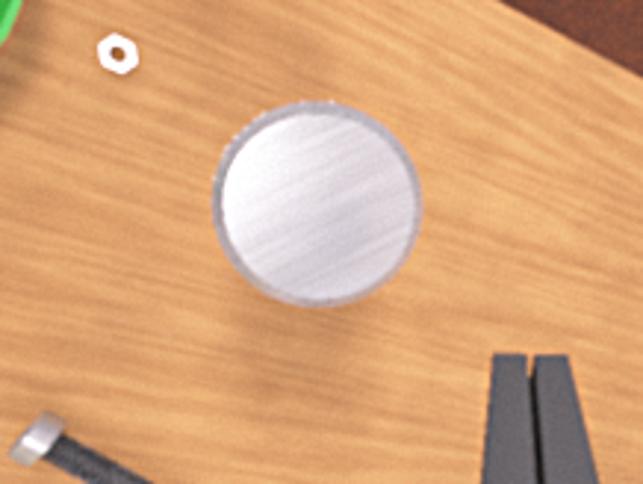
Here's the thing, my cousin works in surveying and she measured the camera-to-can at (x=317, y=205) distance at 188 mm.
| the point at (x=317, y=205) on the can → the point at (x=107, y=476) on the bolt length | 199 mm |
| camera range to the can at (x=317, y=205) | 188 mm |
